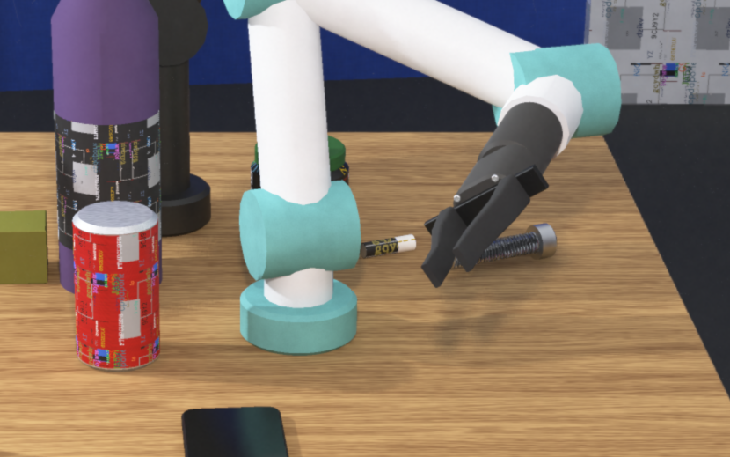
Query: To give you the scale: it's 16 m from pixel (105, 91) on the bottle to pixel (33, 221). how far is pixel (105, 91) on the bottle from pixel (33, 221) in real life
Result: It looks closer to 0.16 m, so I'd double-check that 16 m.
